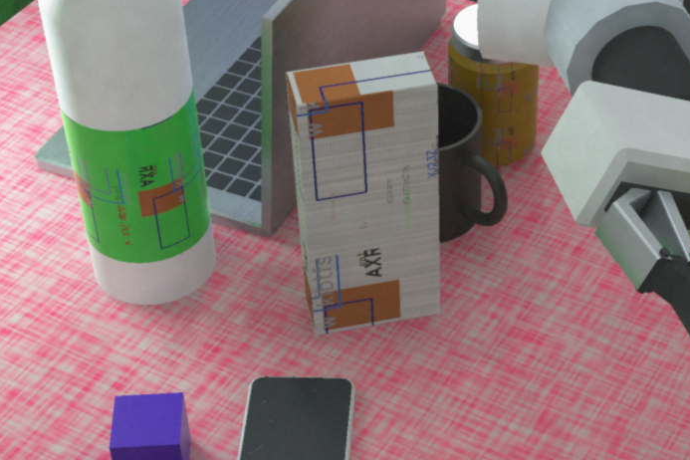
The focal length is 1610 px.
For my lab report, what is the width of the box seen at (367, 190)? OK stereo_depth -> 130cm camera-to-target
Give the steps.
Depth = 130.0 cm (your figure)
Endpoints: (296, 199), (438, 187)
Size in the image = sqrt((438 - 296)^2 + (199 - 187)^2) = 143 px
Physical size = depth * size in the image / focal length = 130.0 * 143 / 1610 = 11.5 cm
